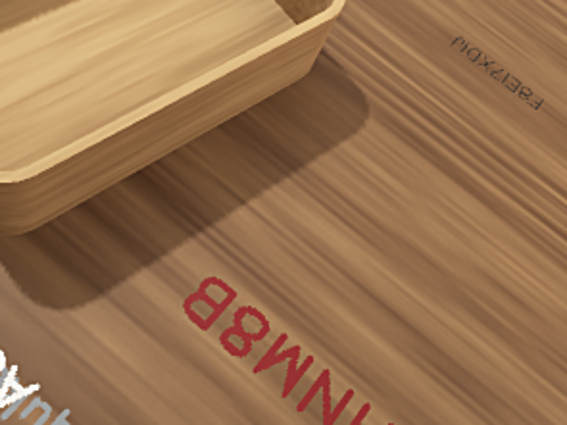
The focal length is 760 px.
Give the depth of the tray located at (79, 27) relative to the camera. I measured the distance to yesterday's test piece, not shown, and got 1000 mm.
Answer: 186 mm
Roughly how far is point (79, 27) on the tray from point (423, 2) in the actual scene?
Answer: 102 mm
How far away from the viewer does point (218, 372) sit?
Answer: 159 mm
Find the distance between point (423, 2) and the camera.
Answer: 228 mm
